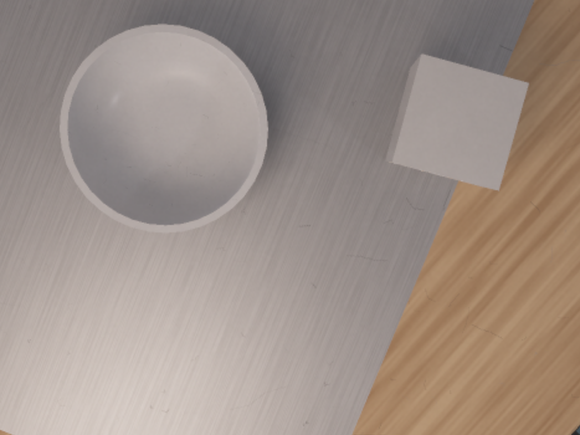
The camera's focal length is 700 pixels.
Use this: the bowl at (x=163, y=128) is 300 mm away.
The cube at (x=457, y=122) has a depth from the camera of 255 mm.
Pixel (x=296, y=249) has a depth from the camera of 305 mm.
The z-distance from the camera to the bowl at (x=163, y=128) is 300 mm.
